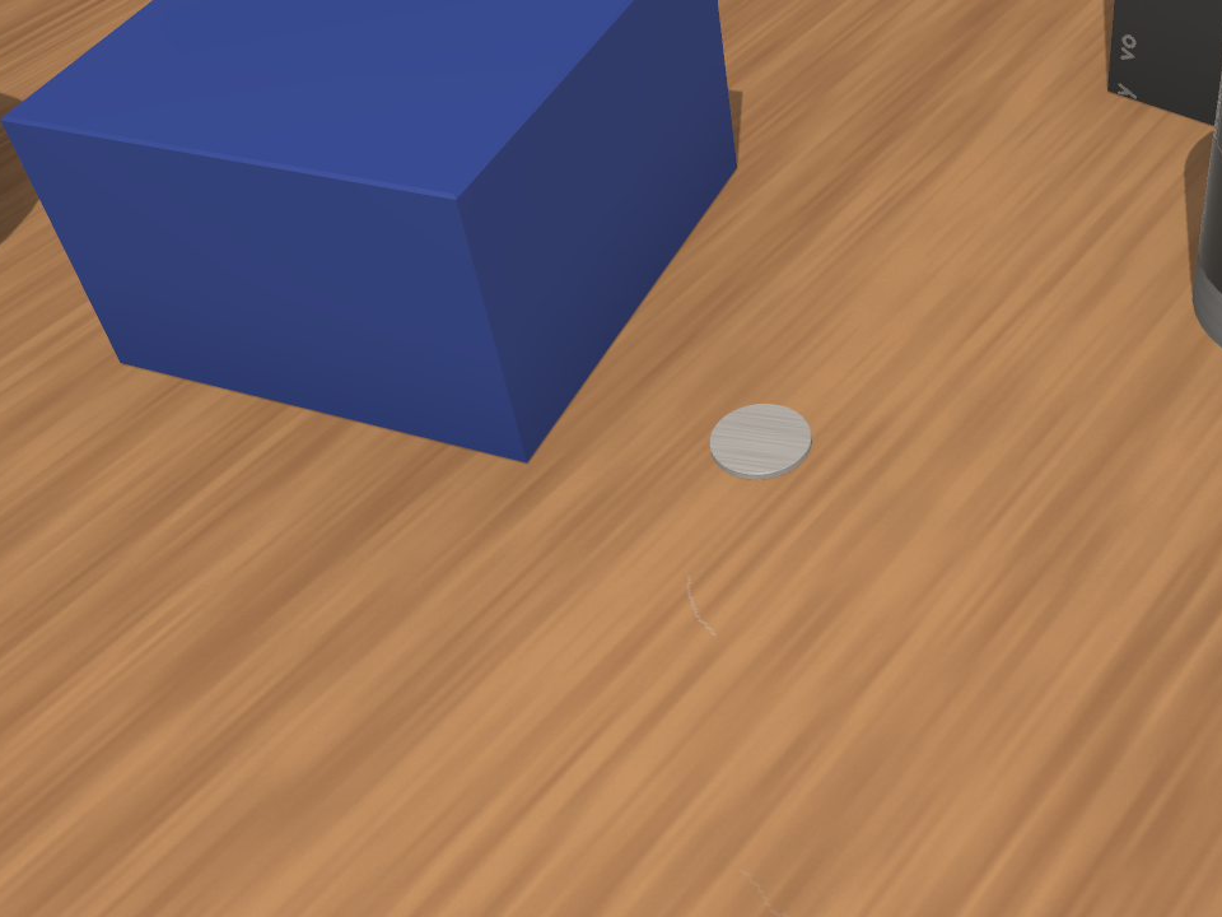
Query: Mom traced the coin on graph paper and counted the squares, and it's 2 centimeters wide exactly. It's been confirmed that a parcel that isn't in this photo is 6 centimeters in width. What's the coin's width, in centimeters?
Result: 2
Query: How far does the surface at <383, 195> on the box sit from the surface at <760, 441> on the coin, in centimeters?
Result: 8.6
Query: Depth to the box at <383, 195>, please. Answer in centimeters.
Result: 27.2
